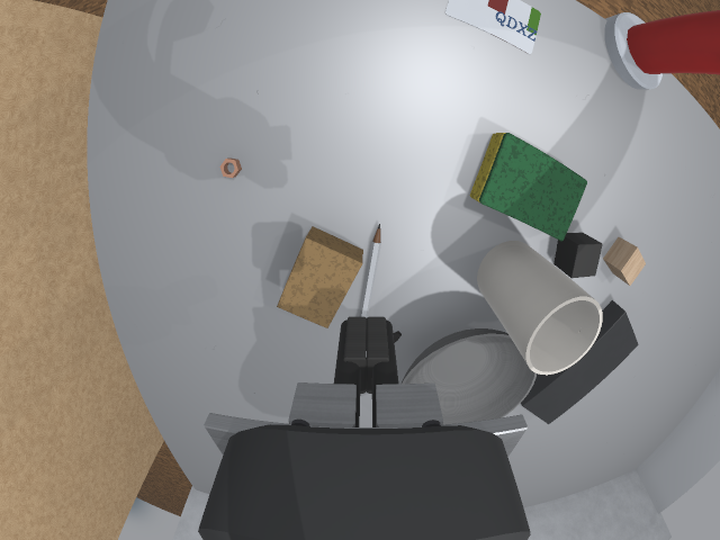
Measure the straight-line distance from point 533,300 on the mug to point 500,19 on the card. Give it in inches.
9.5 inches
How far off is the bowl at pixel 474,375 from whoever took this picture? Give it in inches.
12.9 inches
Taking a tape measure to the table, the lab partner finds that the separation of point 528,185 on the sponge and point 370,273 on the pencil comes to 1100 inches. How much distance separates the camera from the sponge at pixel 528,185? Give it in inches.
8.2 inches
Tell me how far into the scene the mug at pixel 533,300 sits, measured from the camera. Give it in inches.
7.2 inches
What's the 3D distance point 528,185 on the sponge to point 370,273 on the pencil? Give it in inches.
It looks closer to 6.3 inches, so I'd double-check that 1100 inches.
